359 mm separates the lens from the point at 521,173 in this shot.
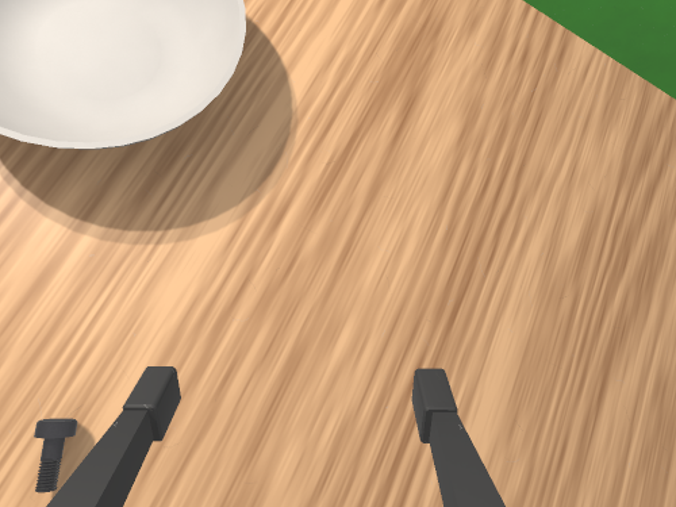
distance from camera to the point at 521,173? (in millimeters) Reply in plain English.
No need to estimate: it's 359 mm.
